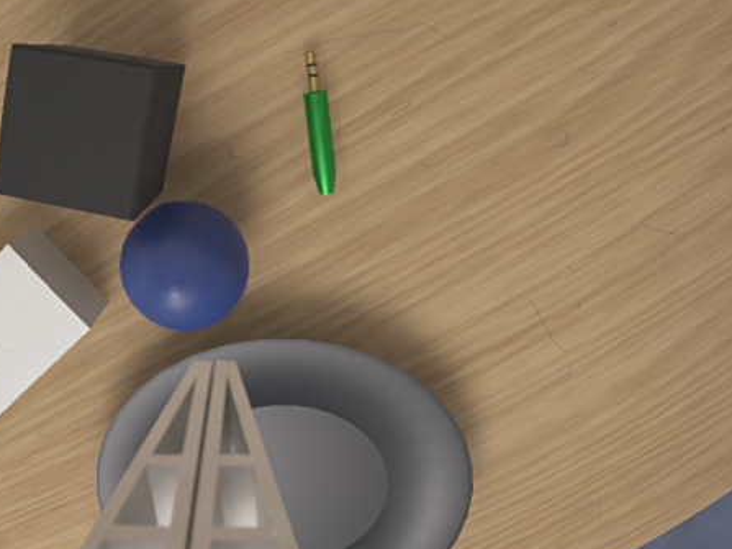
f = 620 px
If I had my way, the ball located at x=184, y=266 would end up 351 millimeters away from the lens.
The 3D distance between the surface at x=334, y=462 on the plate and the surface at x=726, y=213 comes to 197 millimeters.
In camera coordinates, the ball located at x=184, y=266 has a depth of 175 millimeters.
